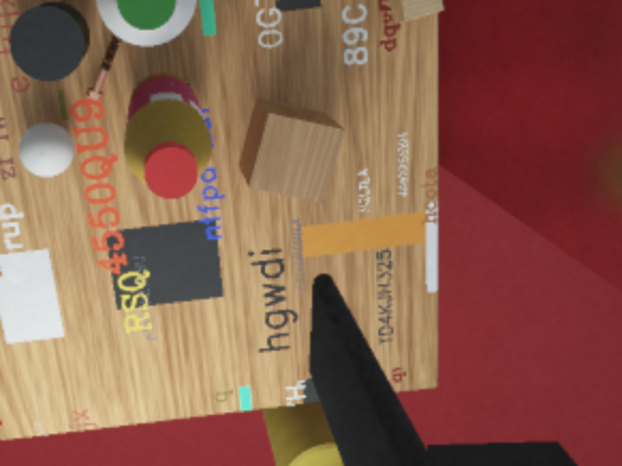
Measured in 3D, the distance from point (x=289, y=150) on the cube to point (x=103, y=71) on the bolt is 154 millimeters.
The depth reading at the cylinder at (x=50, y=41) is 429 millimeters.
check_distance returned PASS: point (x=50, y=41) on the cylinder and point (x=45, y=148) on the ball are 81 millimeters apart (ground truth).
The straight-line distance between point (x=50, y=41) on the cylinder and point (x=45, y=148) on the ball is 81 millimeters.
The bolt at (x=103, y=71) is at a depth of 483 millimeters.
